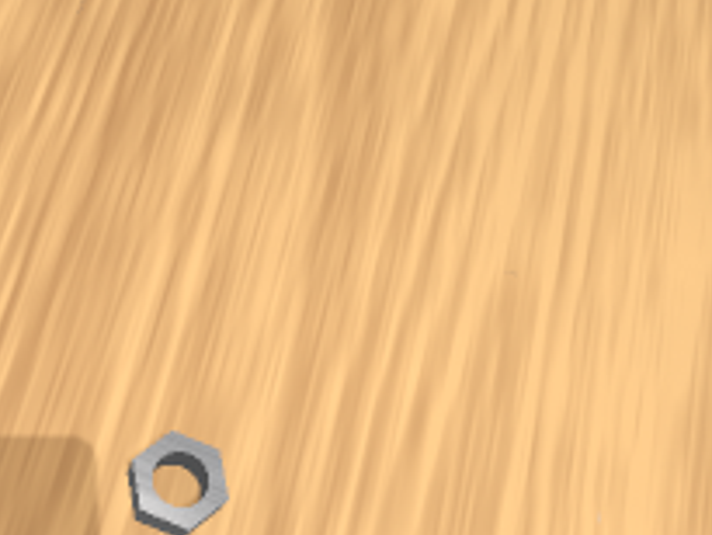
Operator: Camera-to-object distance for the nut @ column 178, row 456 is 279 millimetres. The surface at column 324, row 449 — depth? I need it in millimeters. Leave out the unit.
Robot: 305
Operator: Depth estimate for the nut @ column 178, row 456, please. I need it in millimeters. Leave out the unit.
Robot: 279
